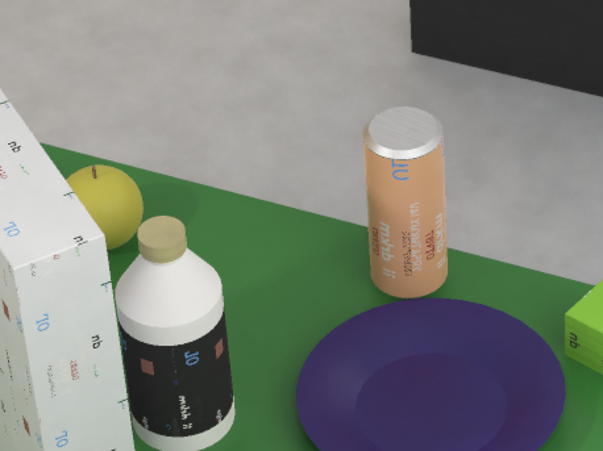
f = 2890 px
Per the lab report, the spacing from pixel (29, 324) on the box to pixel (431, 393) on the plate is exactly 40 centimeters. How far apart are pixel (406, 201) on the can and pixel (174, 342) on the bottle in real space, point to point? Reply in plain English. 22 centimeters
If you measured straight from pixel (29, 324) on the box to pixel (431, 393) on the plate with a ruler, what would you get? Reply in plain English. It comes to 40 centimeters.
